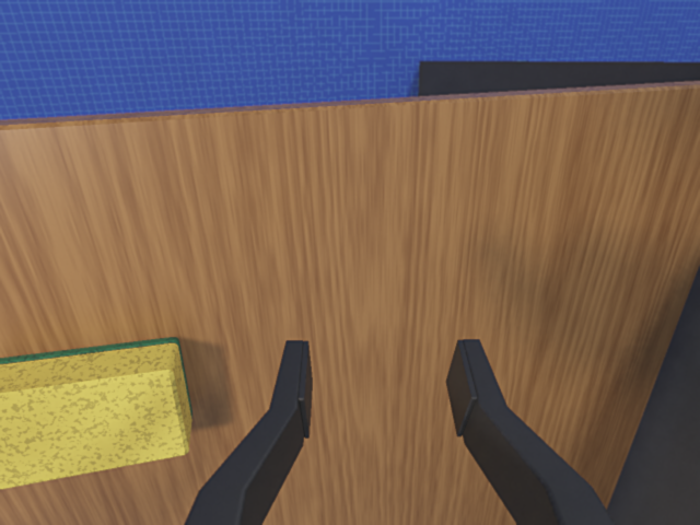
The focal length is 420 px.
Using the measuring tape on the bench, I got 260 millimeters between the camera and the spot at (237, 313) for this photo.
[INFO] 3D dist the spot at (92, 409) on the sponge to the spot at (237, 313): 90 millimeters
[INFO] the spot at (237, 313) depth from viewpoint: 260 millimeters
